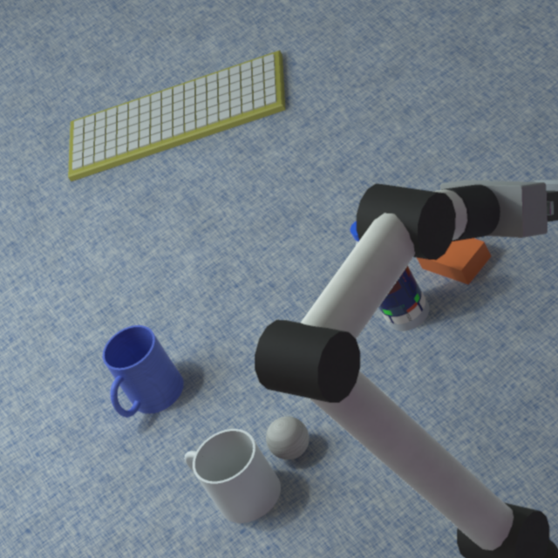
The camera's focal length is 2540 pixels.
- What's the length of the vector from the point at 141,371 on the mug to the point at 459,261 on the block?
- Approximately 0.46 metres
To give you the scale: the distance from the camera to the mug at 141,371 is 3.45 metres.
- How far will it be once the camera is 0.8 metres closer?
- 2.65 metres
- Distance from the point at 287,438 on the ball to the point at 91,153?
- Approximately 0.79 metres
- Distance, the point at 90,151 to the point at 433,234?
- Approximately 1.26 metres
